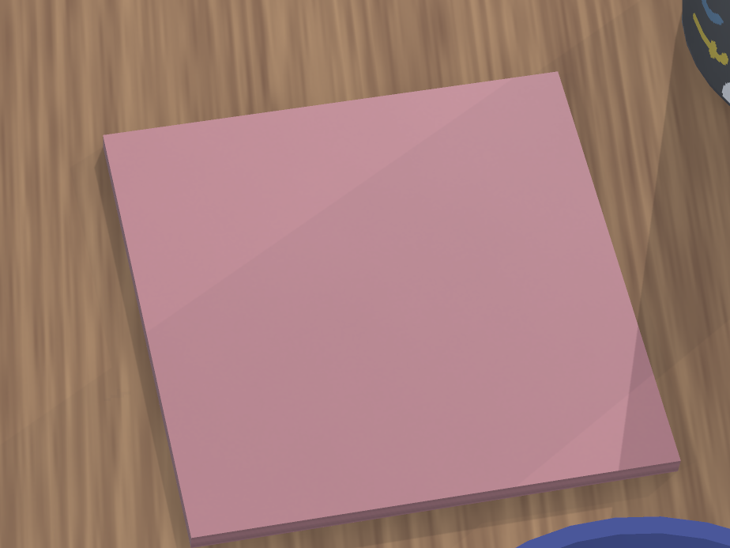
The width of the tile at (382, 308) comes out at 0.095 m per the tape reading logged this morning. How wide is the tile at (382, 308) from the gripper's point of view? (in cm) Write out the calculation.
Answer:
Real span ≈ 9.5 cm (your figure)
No estimate is needed, so the answer is 9.5 cm.
